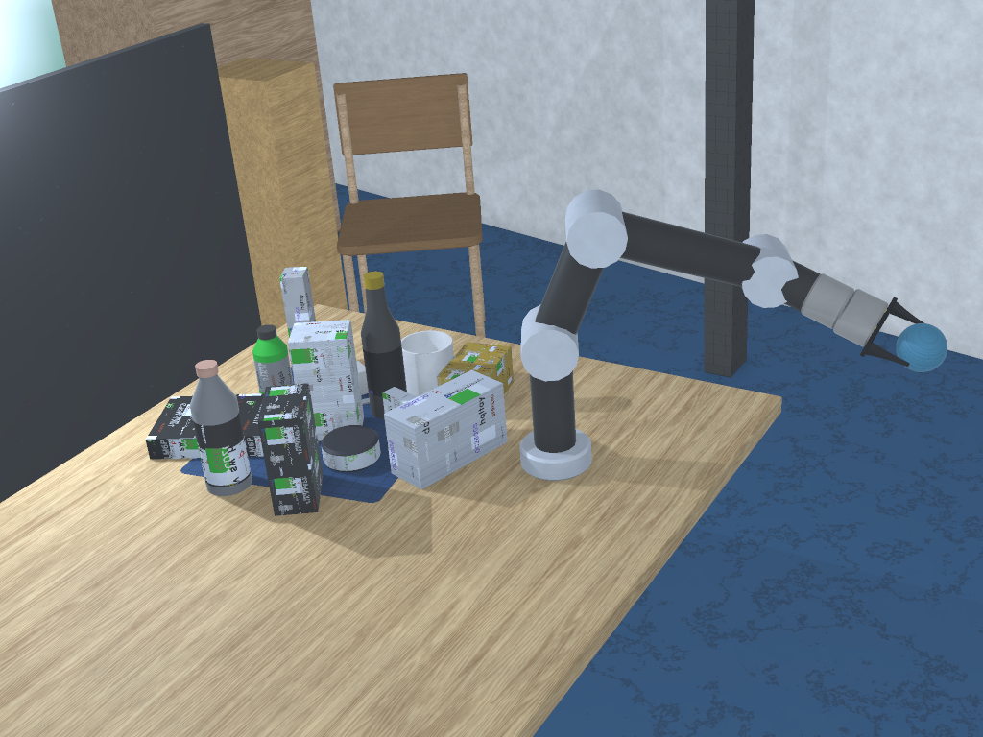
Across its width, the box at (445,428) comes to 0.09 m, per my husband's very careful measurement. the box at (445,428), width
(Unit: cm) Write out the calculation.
Real size = 9.0 cm, as given
So the width is 9.0 cm.
